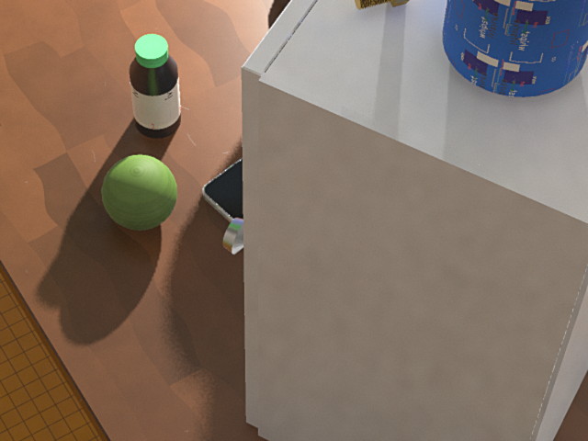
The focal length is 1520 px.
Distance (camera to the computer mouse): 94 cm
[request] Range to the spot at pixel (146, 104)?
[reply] 144.2 cm
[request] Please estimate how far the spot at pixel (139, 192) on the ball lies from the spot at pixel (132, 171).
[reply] 2.1 cm
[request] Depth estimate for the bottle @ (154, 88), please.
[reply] 142.1 cm
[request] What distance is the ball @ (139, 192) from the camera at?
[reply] 137 cm
